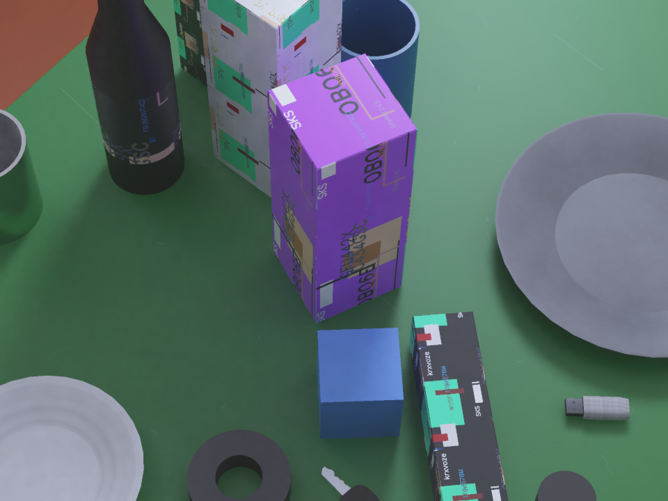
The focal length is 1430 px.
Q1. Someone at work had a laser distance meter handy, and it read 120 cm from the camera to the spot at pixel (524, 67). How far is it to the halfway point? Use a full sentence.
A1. That comes to 60 cm.

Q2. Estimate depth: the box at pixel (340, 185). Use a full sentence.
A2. The z-distance from the camera to the box at pixel (340, 185) is 92.7 cm.

